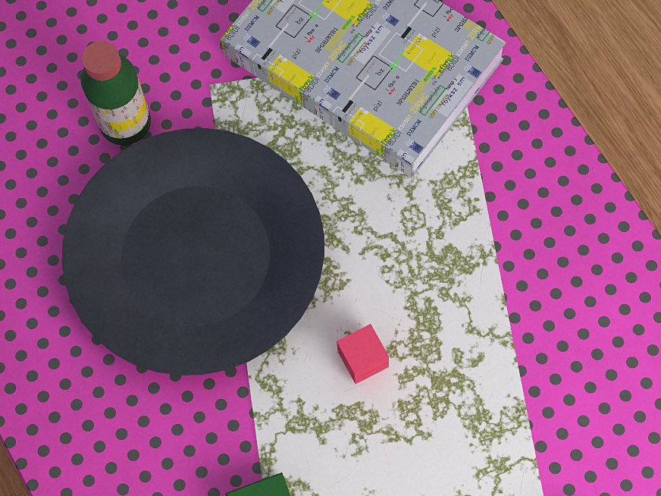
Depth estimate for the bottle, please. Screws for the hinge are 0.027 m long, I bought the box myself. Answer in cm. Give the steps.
Actual size ≈ 4.5 cm
Edges: (88, 102), (138, 82)
Size in the image = √((138 - 88)² + (102 - 82)²) = 54 px
Focal length ≈ 1500 px
Distance = focal length × actual size / size in the image = 1500 × 4.5 / 54 = 125.0 cm
